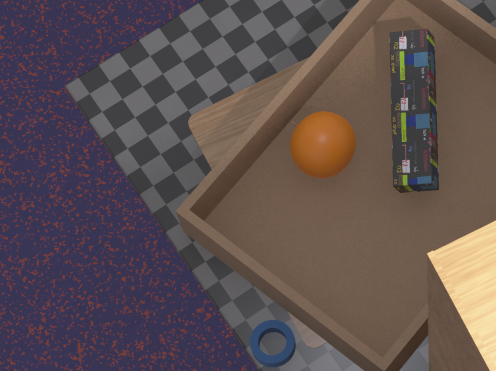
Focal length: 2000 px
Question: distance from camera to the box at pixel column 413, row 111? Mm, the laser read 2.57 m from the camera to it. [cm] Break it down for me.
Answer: Depth = 257.0 cm (from the question)
There's nothing to calculate: the depth is 257.0 cm.
